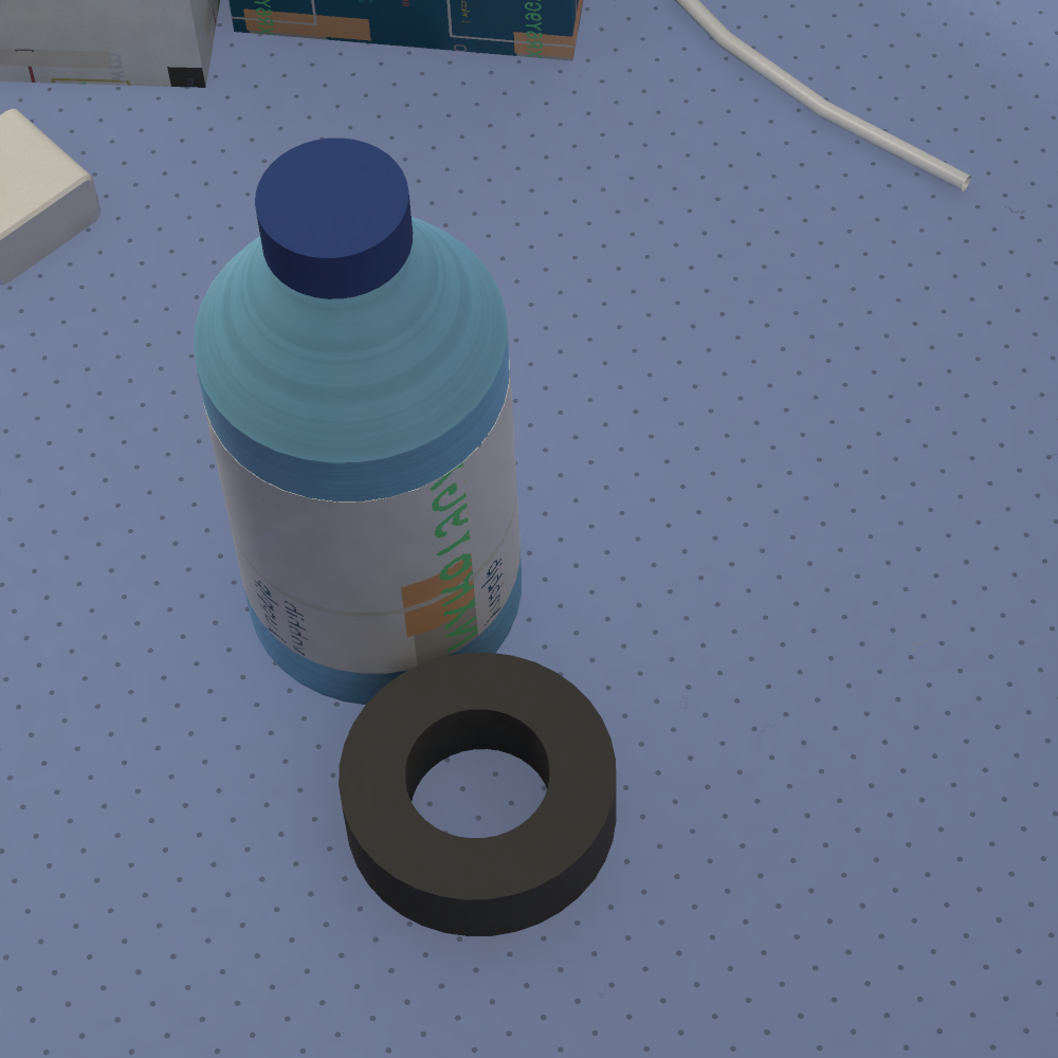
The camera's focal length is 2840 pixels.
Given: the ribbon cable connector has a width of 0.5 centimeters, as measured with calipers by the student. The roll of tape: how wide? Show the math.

Distance from the camera: about 62.2 cm
Endpoints: (340, 794), (616, 794)
Apparent span = 616 - 340 = 276 px
True span = distance from the camera * apparent span / focal length = 62.2 * 276 / 2840 = 6.0 cm
